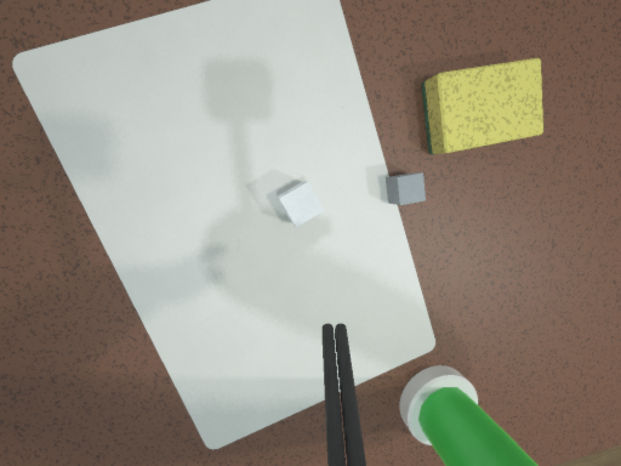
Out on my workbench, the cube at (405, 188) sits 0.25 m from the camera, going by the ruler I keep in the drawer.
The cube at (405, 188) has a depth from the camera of 0.25 m.
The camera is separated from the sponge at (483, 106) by 0.25 m.
